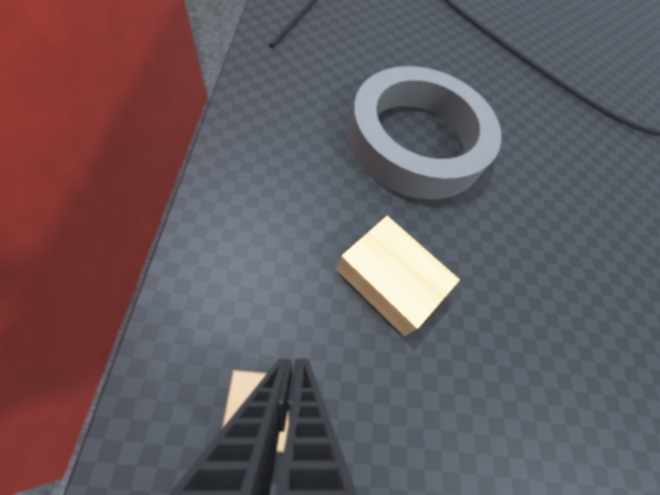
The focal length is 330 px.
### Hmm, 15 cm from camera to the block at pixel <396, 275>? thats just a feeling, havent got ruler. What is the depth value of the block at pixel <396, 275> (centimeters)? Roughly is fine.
18

